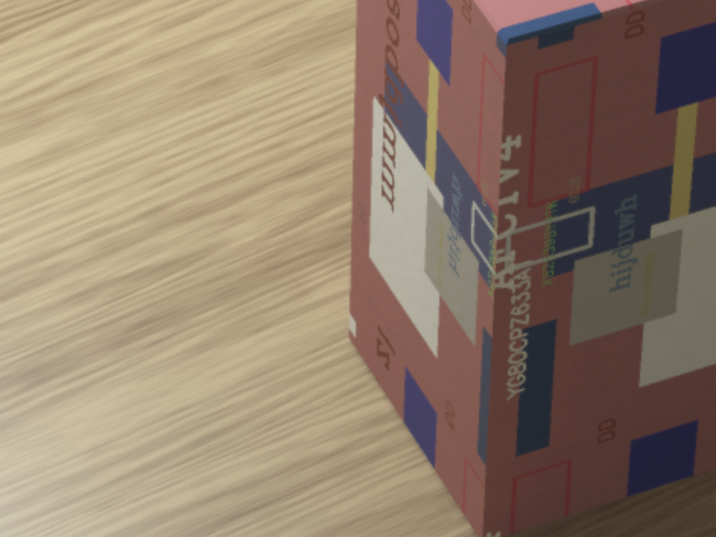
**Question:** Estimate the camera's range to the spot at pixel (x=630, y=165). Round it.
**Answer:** 0.95 metres

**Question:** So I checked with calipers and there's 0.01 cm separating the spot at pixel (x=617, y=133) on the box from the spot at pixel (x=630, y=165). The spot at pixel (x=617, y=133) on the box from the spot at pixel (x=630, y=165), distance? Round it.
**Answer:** That 0.01 cm doesn't fit this picture. I'd estimate 0.01 metres.

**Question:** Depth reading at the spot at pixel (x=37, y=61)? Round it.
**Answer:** 1.1 metres

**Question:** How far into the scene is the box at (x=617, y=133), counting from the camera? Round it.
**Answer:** 0.94 metres

